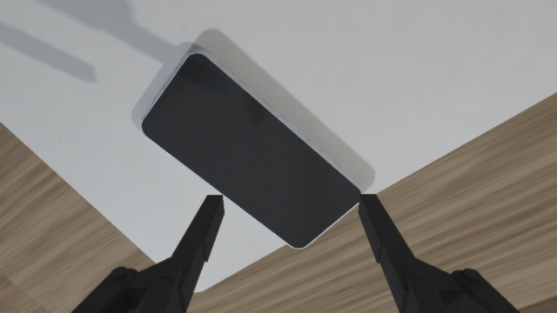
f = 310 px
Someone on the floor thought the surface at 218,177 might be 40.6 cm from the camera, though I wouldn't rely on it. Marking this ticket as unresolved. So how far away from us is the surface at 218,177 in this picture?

~22 cm.

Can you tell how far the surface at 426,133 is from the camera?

~20.5 cm.

